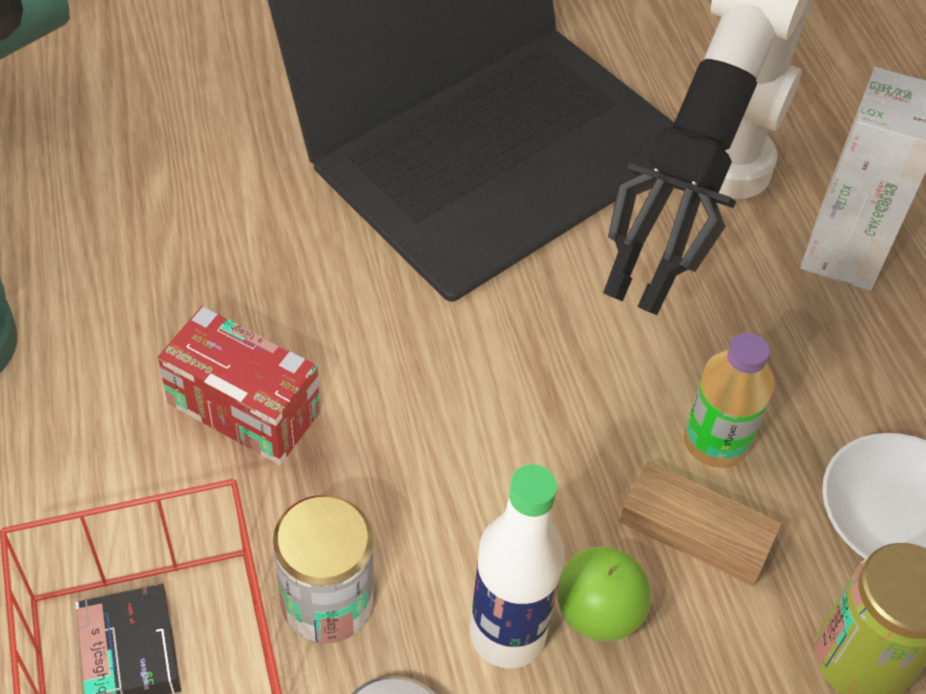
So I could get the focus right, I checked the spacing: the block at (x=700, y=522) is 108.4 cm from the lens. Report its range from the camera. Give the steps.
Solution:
Distance ≈ 108.4 cm (from the question)
There's nothing to calculate: the depth is 108.4 cm.
